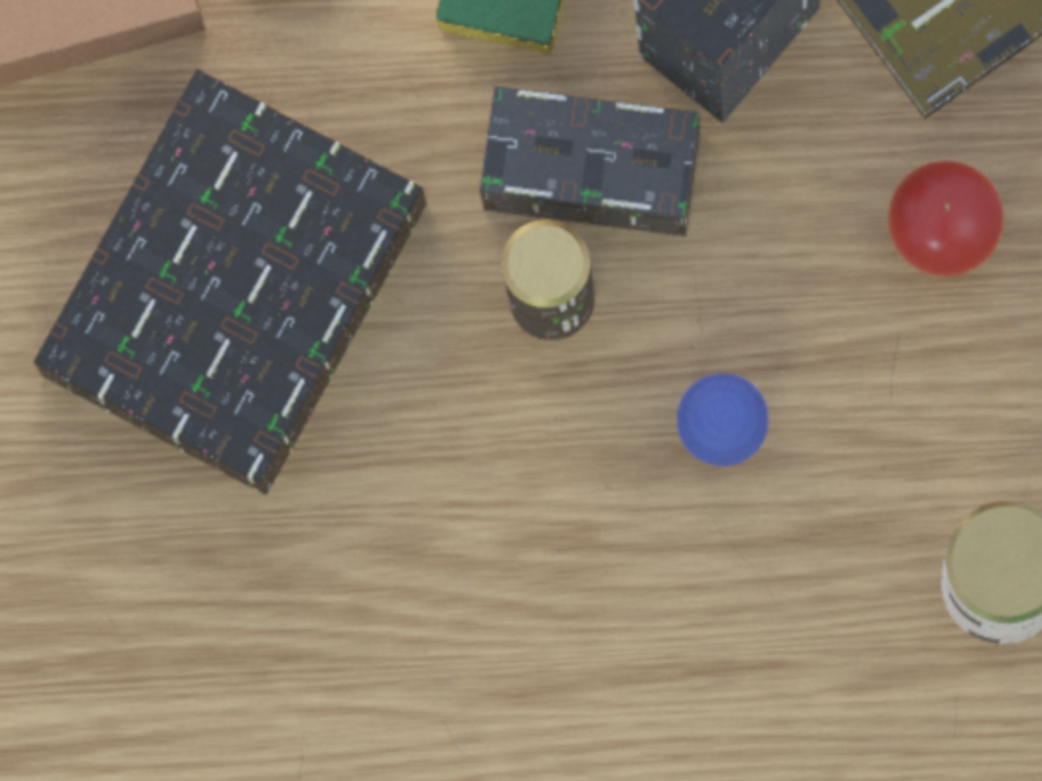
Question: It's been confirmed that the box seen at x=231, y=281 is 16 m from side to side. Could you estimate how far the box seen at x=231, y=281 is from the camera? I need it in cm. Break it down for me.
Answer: 16 m can't be right, so I'll go by the picture.
Physical size: about 16.3 cm
Opposite edges: (114, 217), (348, 345)
Size in the image = sqrt((348 - 114)^2 + (345 - 217)^2) = 267 px
Focal length: about 7170 px
Depth = focal length * physical size / size in the image = 7170 * 16.3 / 267 = 437.7 cm
